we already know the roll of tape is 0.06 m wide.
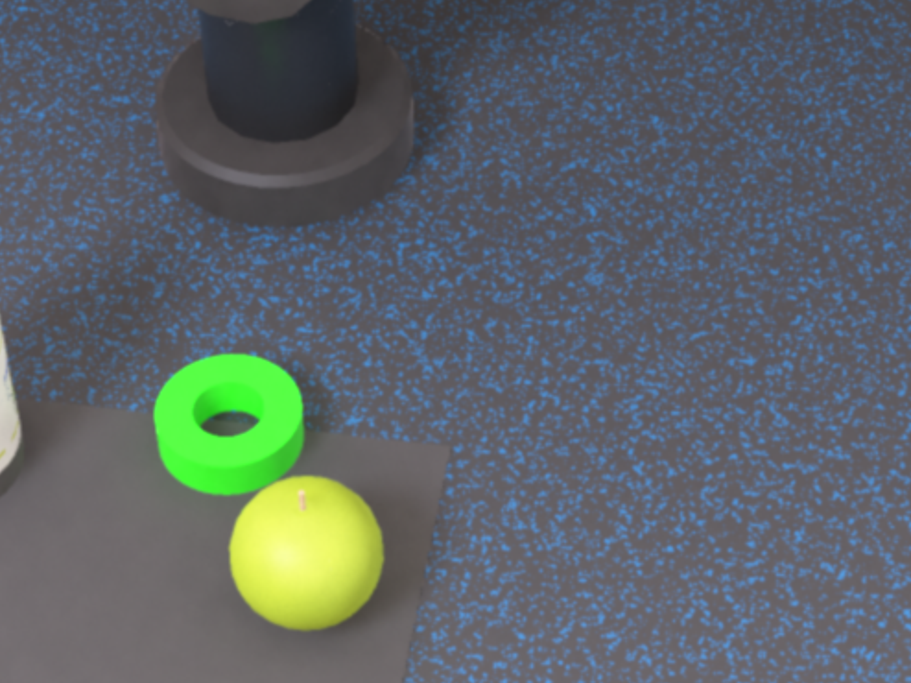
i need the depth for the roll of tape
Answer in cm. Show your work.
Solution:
True size ≈ 6.0 cm (from the question)
Edges: (157, 435), (301, 414)
Size in the image = √((301 − 157)² + (435 − 414)²) = 146 px
Focal length ≈ 2800 px
Distance = focal length × true size / size in the image = 2800 × 6.0 / 146 = 115.1 cm
